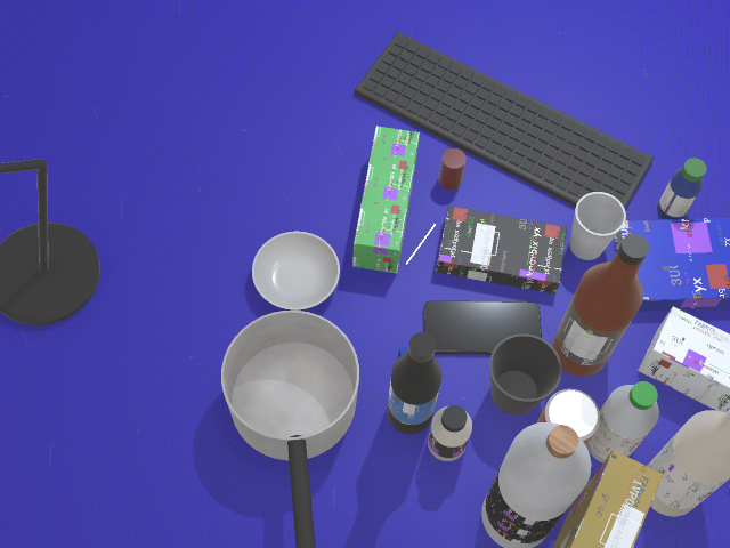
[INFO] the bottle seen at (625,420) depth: 1.26 m
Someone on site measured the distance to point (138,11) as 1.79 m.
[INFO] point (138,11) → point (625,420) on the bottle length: 1.03 m
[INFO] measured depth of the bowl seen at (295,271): 1.58 m
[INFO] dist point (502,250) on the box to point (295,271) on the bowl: 0.3 m
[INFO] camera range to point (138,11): 1.79 m
